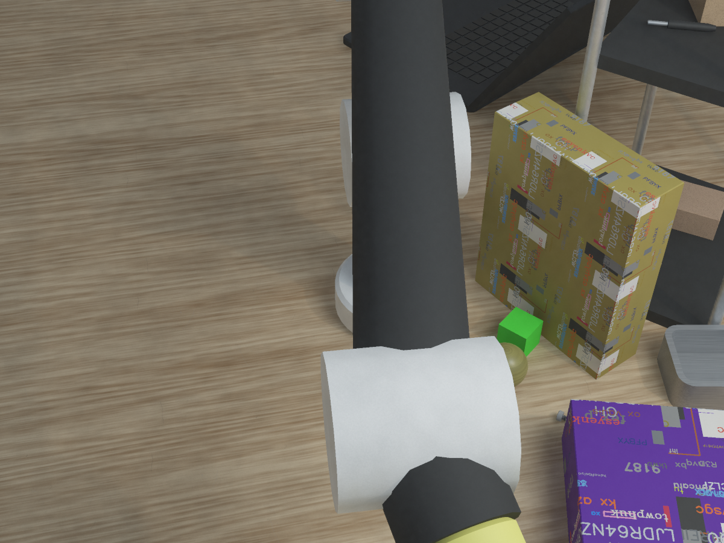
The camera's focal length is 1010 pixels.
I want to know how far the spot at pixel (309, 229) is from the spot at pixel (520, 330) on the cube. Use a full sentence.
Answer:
The straight-line distance between the spot at pixel (520, 330) on the cube and the spot at pixel (309, 229) is 27.6 centimetres.
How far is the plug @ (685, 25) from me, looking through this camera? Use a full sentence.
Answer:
The plug @ (685, 25) sits 88.5 centimetres from the camera.
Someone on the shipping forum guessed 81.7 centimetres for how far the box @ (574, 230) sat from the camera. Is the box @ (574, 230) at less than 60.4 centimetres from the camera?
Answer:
no
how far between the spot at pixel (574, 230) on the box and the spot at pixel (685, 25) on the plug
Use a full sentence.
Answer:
A string stretched from the spot at pixel (574, 230) on the box to the spot at pixel (685, 25) on the plug would measure 20.6 centimetres.
